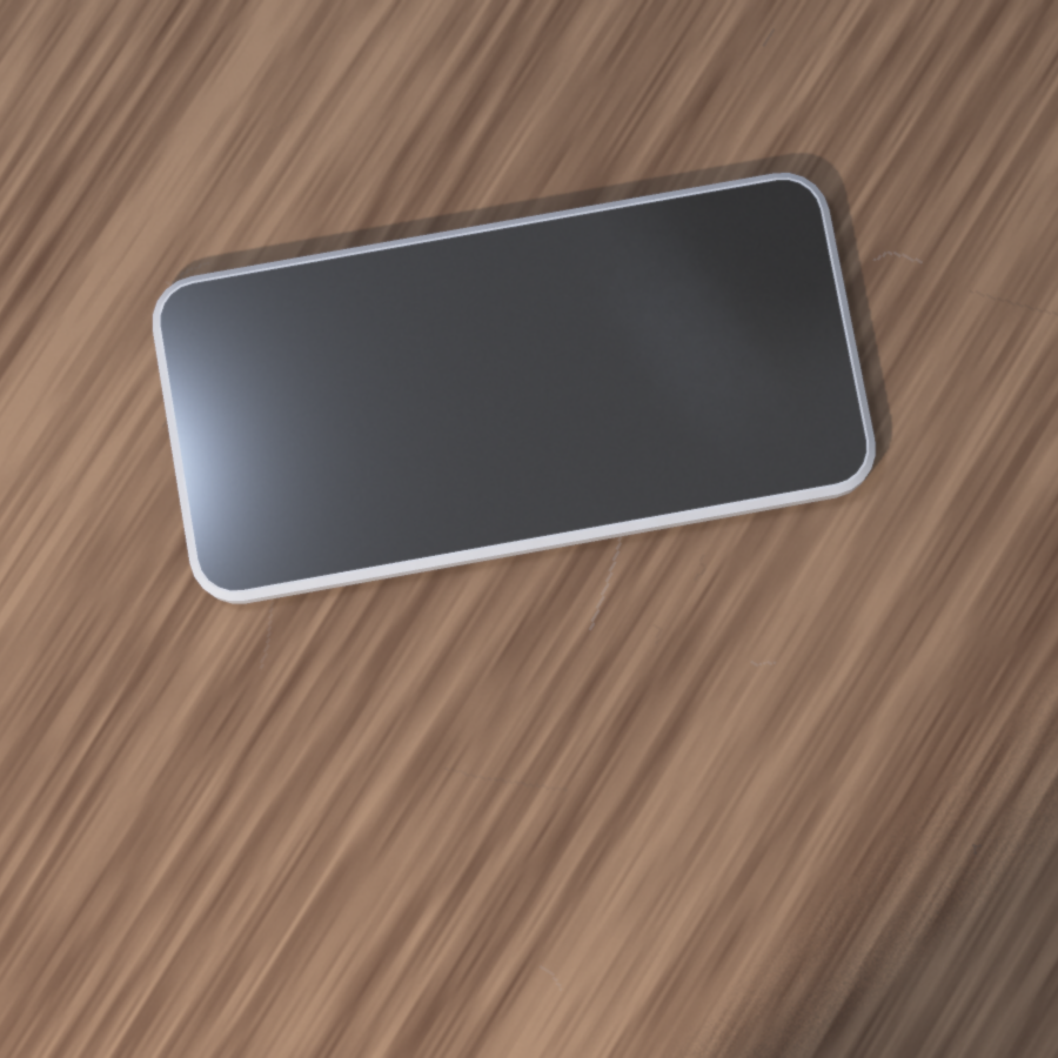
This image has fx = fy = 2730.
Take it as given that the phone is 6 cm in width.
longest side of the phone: 12 cm
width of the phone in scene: 6 cm
